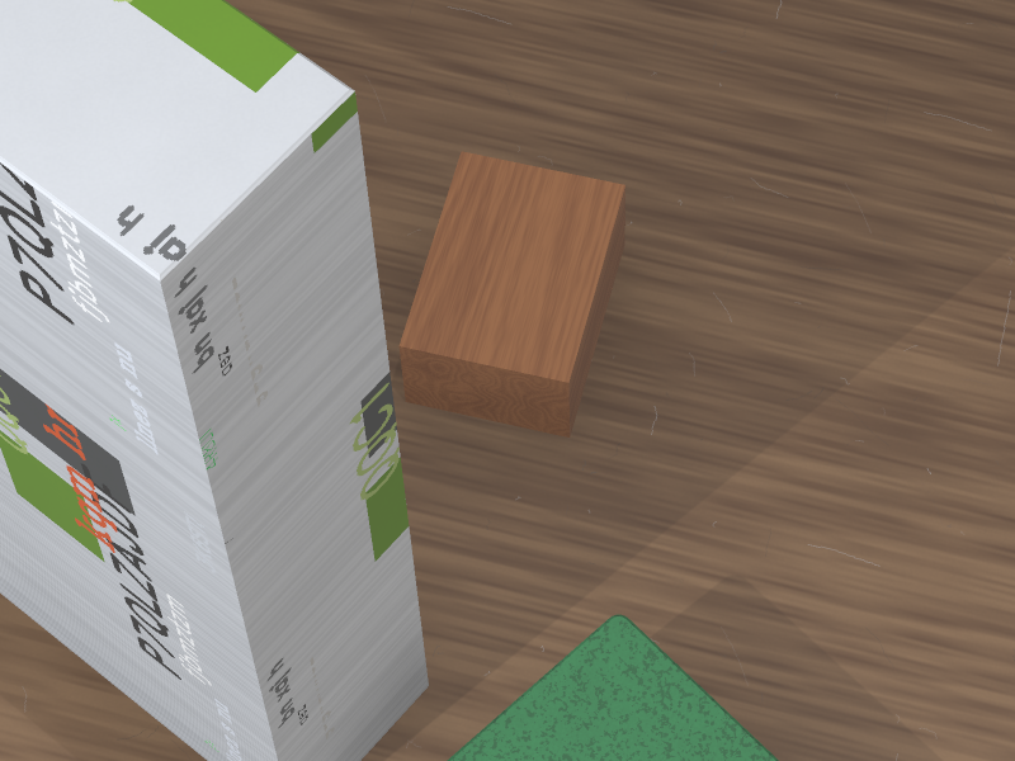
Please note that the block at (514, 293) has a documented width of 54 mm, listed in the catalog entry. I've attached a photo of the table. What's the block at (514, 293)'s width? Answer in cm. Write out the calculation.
Actual size ≈ 5.4 cm (from the question)
So the width is 5.4 cm.
